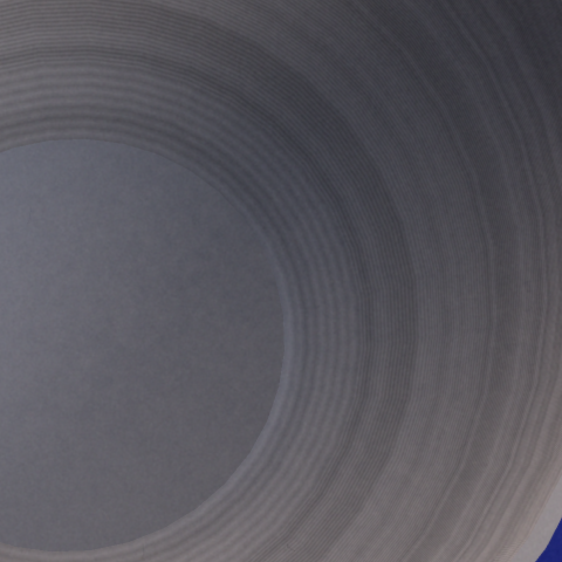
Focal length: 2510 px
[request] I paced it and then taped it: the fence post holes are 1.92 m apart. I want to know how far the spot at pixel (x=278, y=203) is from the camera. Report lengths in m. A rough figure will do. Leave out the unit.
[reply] 0.47
